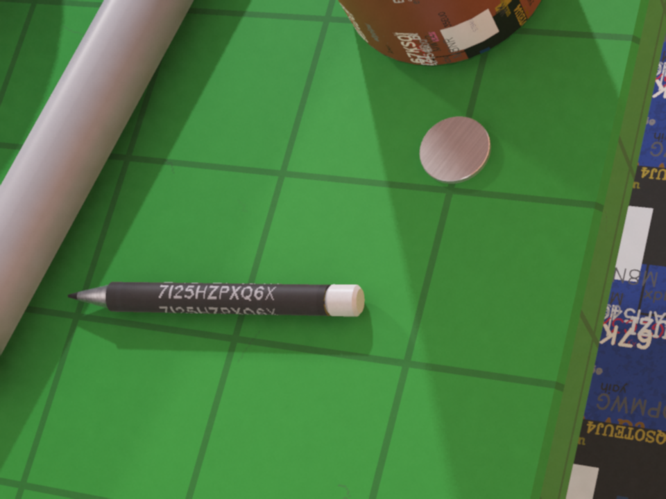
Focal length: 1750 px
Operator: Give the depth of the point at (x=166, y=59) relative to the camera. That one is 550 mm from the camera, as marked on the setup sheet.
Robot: 550 mm
